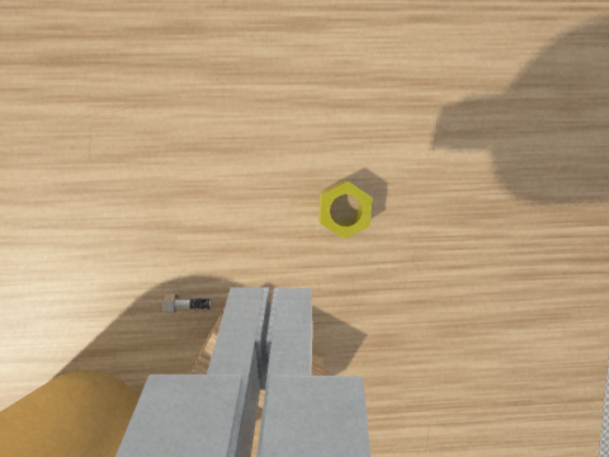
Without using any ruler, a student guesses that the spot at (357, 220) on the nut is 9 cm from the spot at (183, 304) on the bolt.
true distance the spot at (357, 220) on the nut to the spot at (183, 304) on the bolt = 10 cm
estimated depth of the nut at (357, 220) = 22 cm
